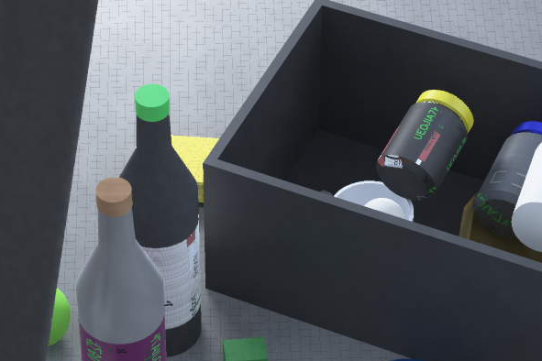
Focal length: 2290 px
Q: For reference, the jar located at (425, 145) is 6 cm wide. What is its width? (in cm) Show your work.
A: Actual size ≈ 6.0 cm (from the question)
So the width is 6.0 cm.
